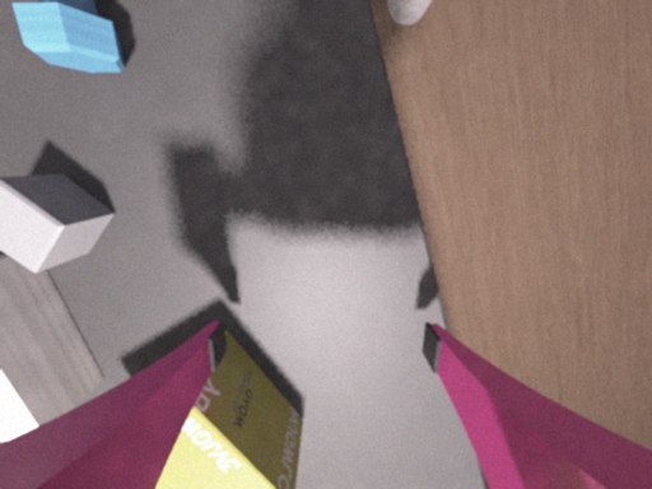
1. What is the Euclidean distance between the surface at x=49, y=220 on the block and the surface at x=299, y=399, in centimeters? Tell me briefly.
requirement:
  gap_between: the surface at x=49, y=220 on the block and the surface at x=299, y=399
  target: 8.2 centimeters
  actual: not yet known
roughly 14.9 centimeters
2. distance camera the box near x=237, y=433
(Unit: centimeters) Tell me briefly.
It's 11.8 centimeters away.
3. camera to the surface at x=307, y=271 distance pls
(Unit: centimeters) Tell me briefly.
Its depth is about 13.5 centimeters.
